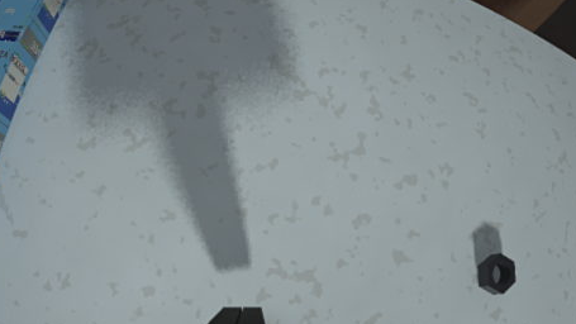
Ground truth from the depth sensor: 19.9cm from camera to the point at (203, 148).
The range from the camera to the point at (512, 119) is 22.8cm.
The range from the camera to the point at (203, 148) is 19.9cm.
